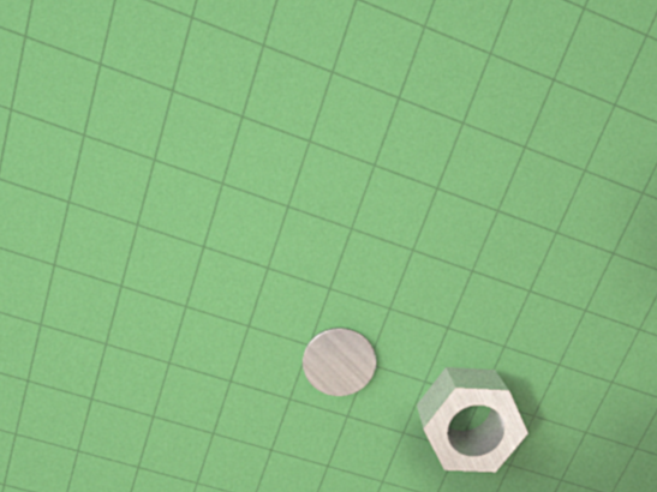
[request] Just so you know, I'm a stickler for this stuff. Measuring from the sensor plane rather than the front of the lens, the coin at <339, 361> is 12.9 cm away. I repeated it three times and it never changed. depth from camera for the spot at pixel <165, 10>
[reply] 11.5 cm.
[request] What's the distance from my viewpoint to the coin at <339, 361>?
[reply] 12.9 cm.
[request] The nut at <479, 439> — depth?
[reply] 12.9 cm.
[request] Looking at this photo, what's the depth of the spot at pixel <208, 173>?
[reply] 12.2 cm.
